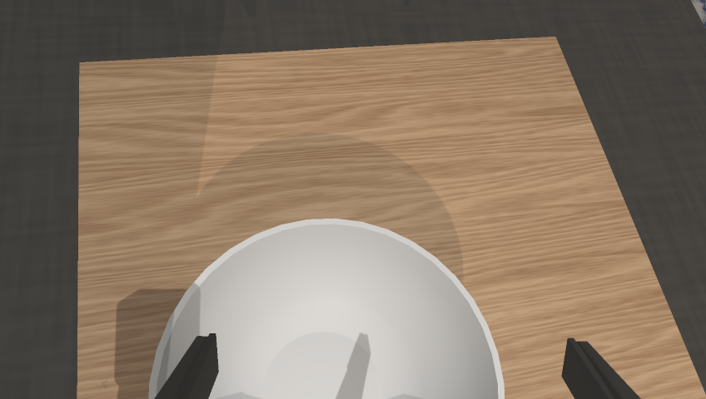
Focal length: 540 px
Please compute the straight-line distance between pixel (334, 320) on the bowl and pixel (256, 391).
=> 53 millimeters
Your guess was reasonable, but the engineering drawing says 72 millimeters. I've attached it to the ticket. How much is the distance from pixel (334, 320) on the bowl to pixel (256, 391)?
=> 72 millimeters
